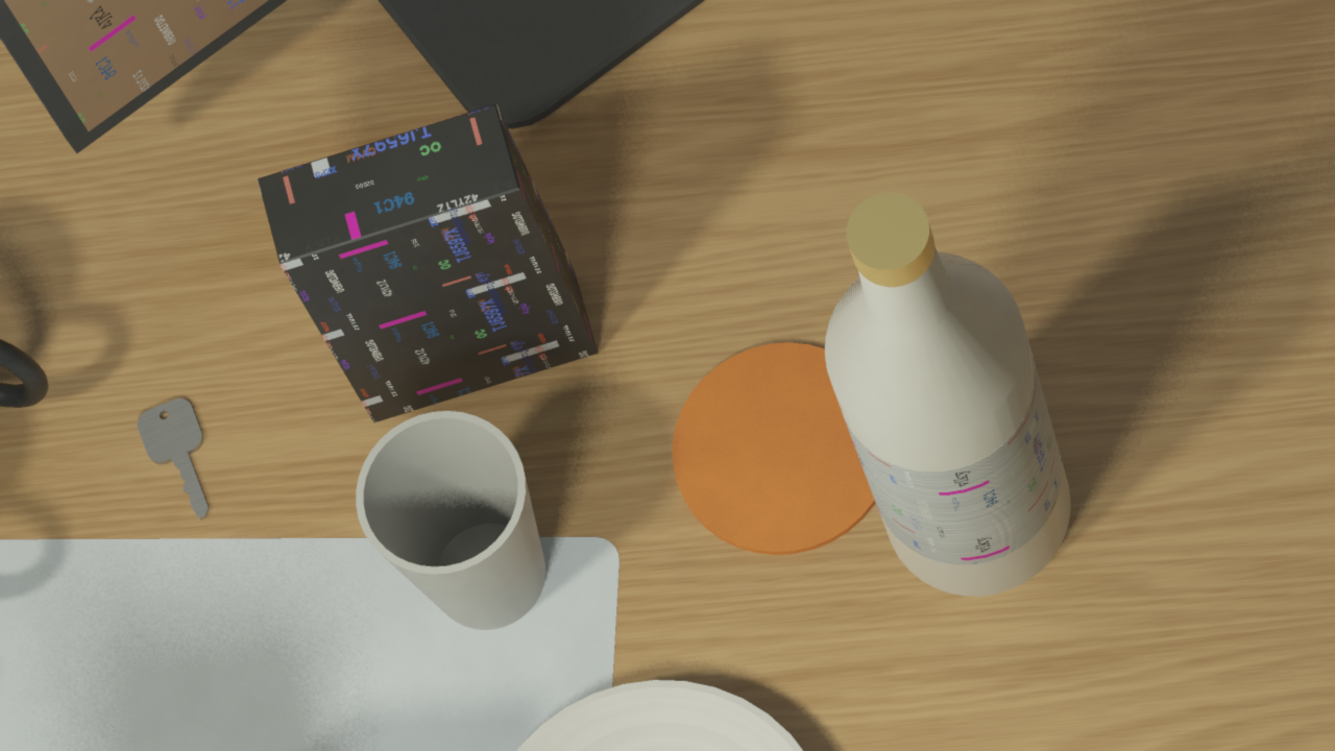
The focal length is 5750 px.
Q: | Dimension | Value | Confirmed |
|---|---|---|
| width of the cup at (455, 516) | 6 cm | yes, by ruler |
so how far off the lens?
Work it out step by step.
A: Physical size ≈ 6.0 cm (from the question)
Opposite edges: (407, 577), (517, 456)
Apparent size = sqrt((517 - 407)^2 + (577 - 456)^2) = 164 px
Depth = focal length * physical size / apparent size = 5750 * 6.0 / 164 = 210.4 cm
